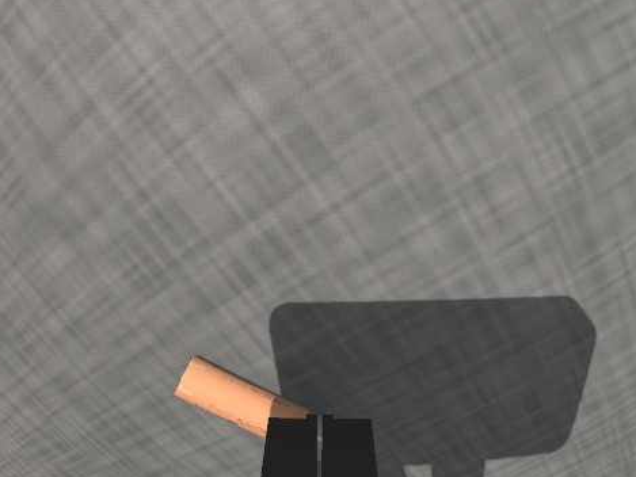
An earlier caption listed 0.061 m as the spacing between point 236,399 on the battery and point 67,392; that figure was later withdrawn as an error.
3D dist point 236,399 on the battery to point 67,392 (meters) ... 0.056
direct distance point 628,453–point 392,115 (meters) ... 0.129
